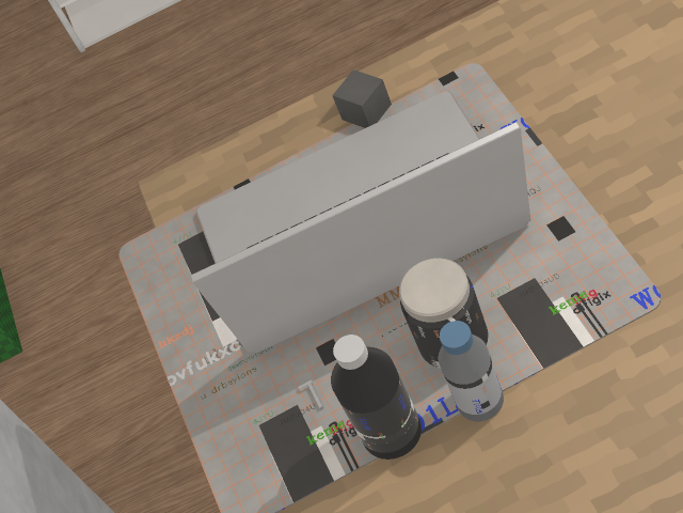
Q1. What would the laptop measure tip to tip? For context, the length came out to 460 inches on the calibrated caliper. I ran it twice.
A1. That 460 inches doesn't fit this picture. I'd estimate 13.6 inches.

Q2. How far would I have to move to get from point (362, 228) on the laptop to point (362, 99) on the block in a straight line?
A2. 12.5 inches or so.

